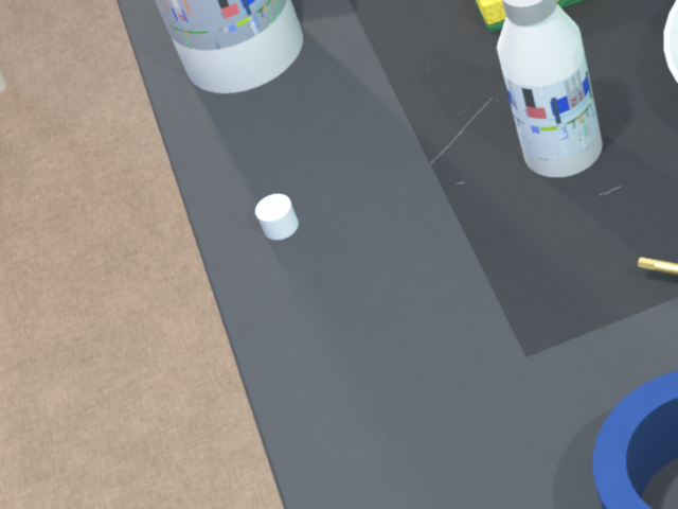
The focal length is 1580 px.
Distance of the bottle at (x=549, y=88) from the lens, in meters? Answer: Looks like 0.915 meters.
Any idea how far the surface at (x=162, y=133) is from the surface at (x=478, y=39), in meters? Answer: I'd say 0.227 meters.
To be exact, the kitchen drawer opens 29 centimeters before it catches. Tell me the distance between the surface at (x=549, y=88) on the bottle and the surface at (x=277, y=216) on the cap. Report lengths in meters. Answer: Around 0.189 meters.
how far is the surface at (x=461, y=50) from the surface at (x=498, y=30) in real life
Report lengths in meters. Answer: approx 0.029 meters
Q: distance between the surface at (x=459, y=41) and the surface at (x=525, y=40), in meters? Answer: Roughly 0.182 meters.
